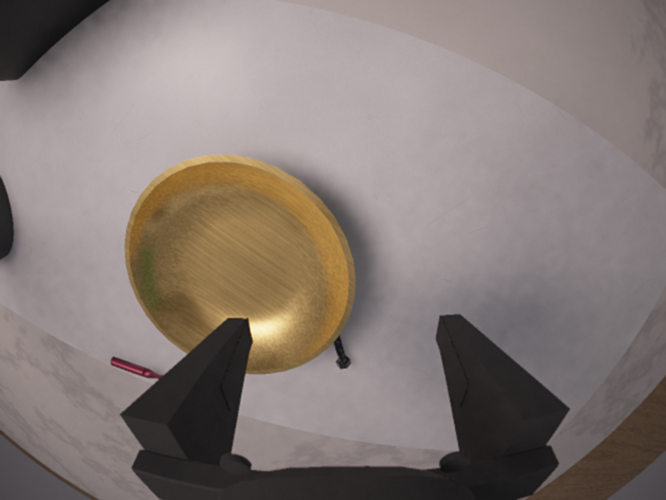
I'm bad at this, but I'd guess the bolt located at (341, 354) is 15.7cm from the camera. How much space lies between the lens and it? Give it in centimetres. About 18.5cm.
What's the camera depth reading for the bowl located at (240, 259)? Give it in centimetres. Looks like 16.5cm.
